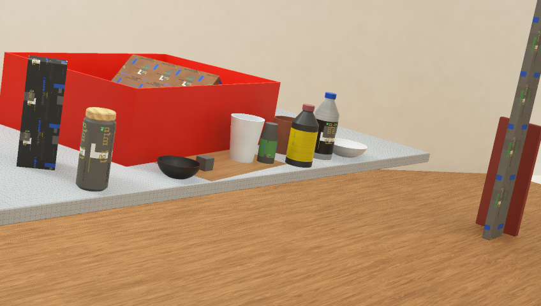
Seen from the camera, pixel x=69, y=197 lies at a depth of 1.5 m.
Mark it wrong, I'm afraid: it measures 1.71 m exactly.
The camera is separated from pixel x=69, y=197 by 1.71 m.
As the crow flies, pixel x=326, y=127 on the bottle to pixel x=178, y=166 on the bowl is 0.65 m.
